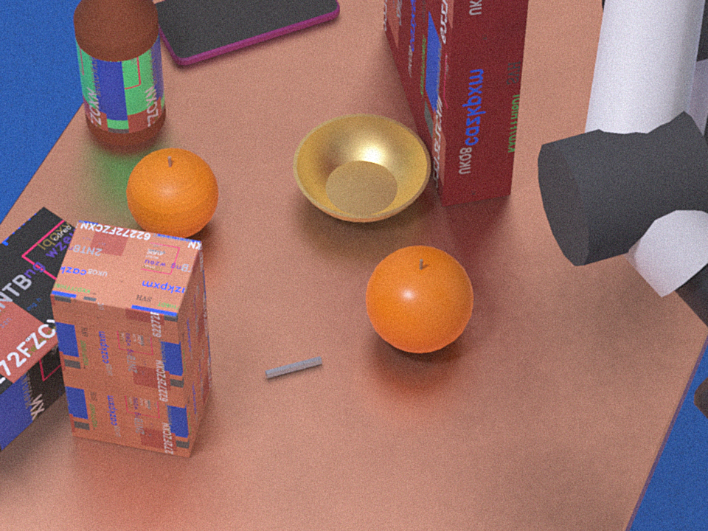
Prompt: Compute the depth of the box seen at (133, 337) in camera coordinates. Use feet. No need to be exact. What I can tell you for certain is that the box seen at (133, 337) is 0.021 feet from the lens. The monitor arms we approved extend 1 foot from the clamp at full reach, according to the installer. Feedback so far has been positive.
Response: I think there's been a mix-up: it looks like 5 feet, not 0.021 feet.

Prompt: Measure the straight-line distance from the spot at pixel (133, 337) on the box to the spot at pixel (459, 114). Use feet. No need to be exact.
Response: About 1 foot

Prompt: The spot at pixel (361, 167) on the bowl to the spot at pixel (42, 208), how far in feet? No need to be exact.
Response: About 1 foot

